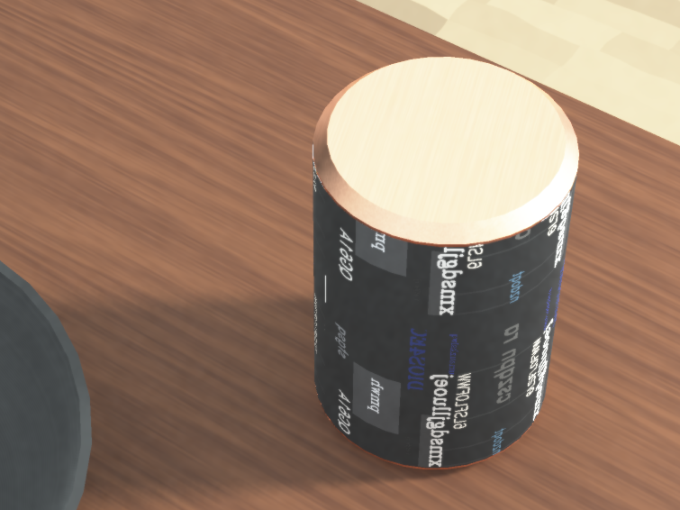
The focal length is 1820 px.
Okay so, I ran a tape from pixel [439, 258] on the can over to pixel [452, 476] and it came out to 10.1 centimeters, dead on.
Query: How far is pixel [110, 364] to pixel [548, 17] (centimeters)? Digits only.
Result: 131.9
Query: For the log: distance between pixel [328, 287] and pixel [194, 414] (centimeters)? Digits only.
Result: 7.9
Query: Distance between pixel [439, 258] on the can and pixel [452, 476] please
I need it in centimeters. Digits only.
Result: 10.1
